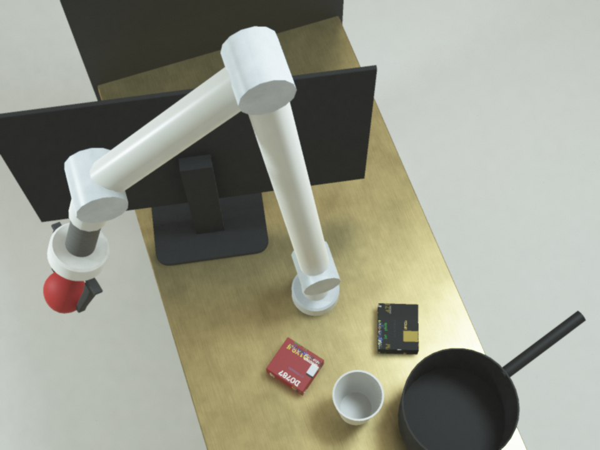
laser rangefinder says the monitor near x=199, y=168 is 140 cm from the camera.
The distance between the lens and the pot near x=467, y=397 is 150 cm.
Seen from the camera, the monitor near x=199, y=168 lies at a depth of 140 cm.
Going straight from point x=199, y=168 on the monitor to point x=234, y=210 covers 23 cm.
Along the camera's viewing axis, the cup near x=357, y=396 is 150 cm out.
